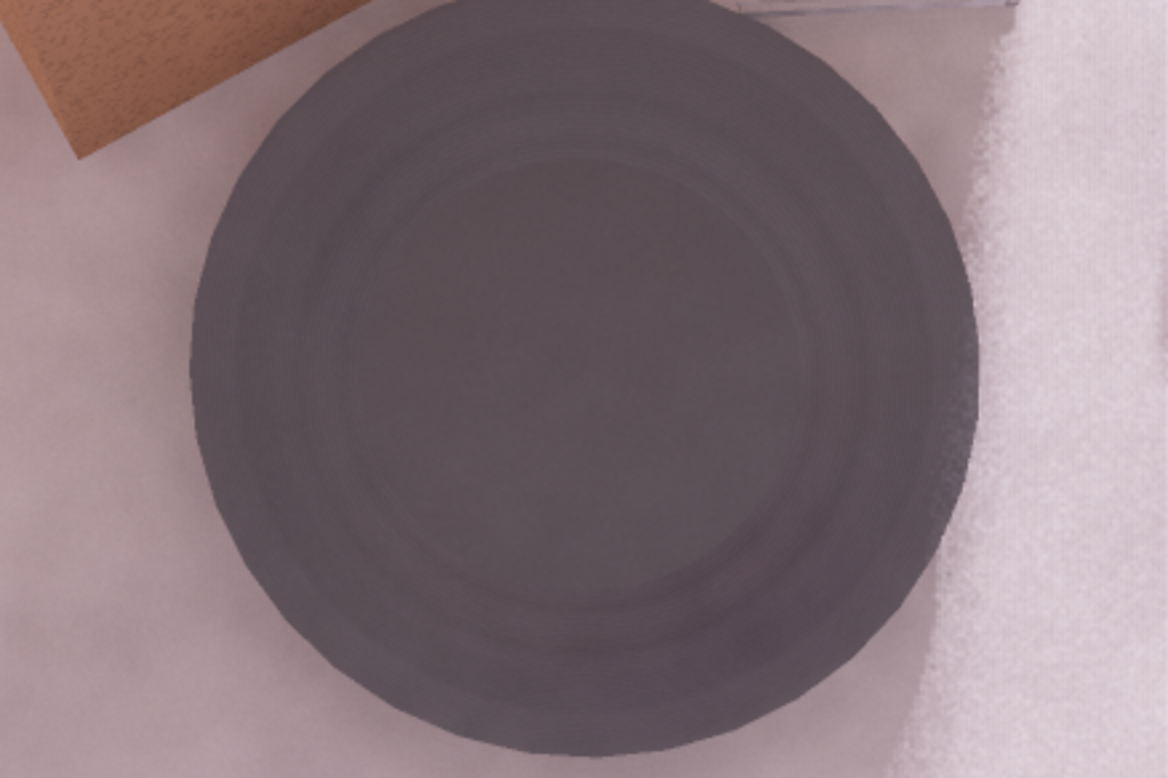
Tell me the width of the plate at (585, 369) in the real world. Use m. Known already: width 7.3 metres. About 0.199 metres, going by the photo. Is 7.3 metres a typo?
